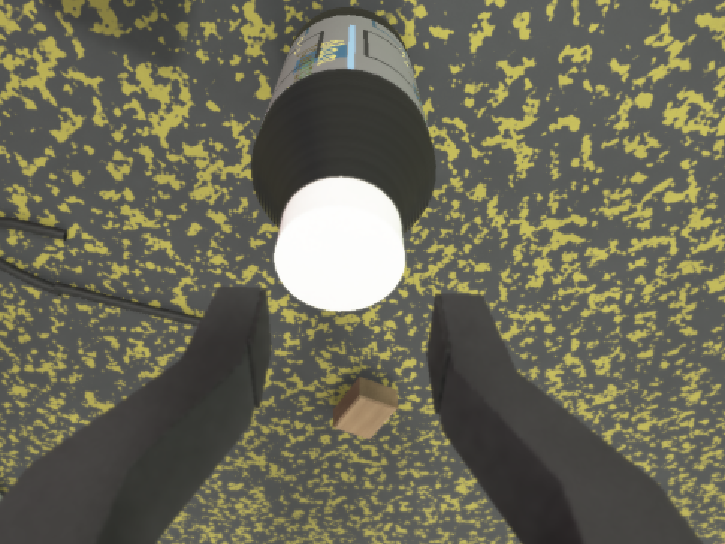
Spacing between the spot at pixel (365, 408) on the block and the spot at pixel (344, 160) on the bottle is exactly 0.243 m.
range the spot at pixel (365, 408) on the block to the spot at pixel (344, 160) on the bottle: 0.243 m.
